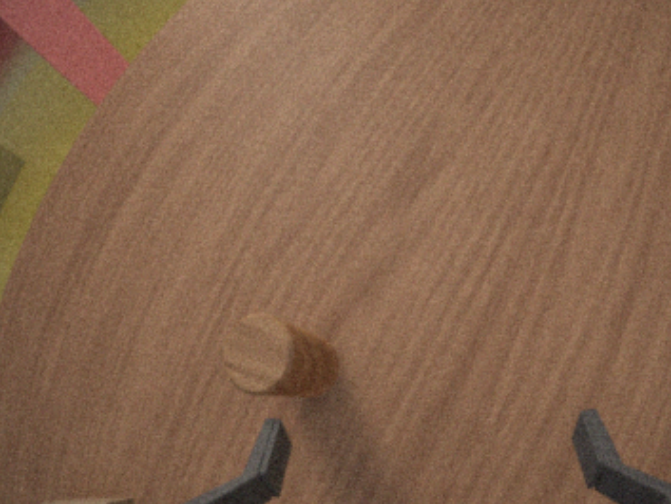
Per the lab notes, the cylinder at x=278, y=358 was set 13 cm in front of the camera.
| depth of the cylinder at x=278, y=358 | 13 cm |
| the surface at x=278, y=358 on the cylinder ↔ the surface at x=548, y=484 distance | 12 cm |
